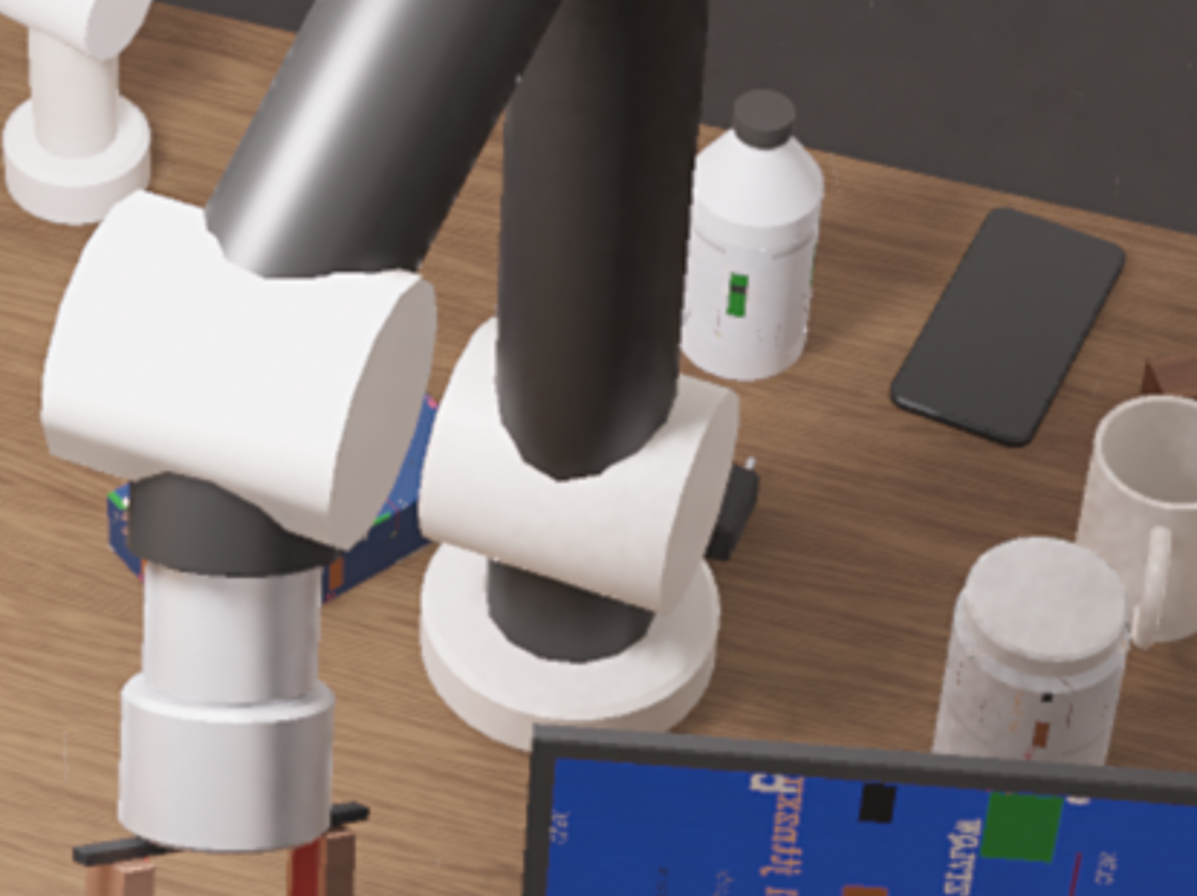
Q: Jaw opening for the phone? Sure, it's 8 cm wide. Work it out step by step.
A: Actual span ≈ 8.0 cm (from the question)
Answer: 8.0 cm
